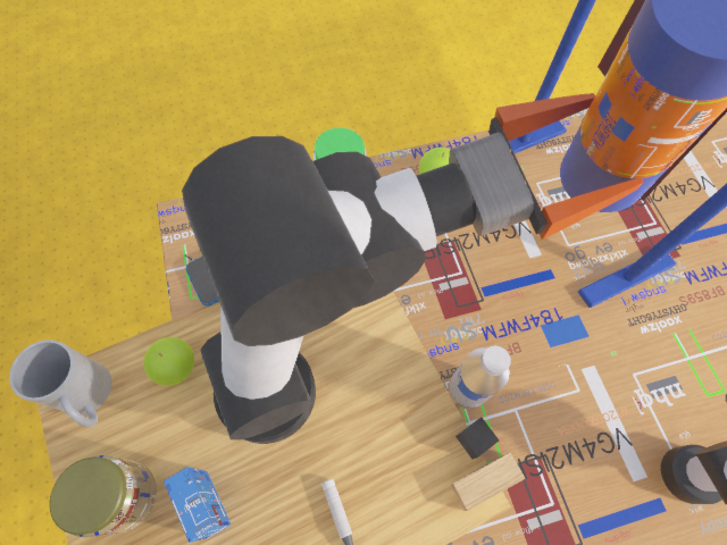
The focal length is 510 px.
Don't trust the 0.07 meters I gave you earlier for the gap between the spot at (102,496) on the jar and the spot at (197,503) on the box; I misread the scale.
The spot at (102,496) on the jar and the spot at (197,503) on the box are 0.1 meters apart.
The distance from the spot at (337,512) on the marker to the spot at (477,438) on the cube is 0.19 meters.
